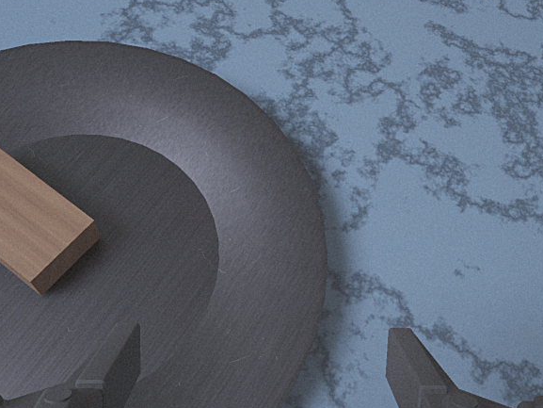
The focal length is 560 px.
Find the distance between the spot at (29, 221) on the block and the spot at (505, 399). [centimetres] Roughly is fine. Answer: Looks like 23 cm.
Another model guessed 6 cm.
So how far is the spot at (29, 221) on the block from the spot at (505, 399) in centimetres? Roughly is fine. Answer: The distance is about 23 cm.
